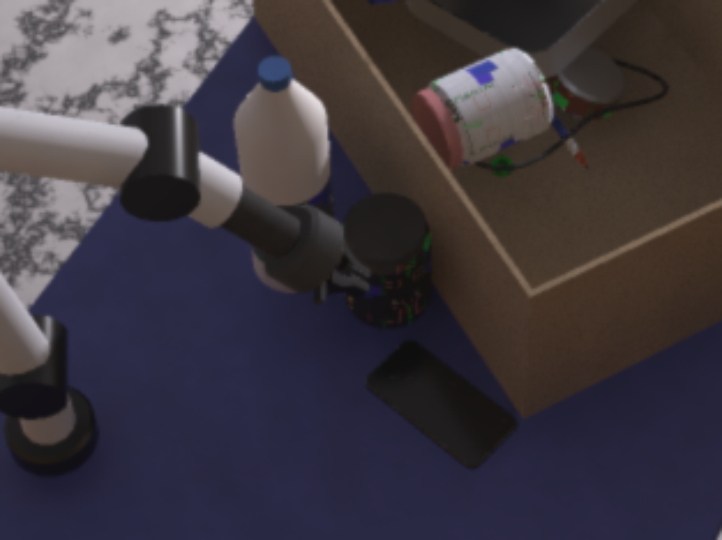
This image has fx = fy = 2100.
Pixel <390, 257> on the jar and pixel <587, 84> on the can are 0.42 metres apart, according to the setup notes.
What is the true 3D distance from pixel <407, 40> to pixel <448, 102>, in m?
A straight line from pixel <407, 40> to pixel <448, 102> would be 0.39 metres long.
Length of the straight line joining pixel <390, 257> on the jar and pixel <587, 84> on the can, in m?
Measured in 3D, the distance from pixel <390, 257> on the jar to pixel <587, 84> on the can is 0.42 metres.
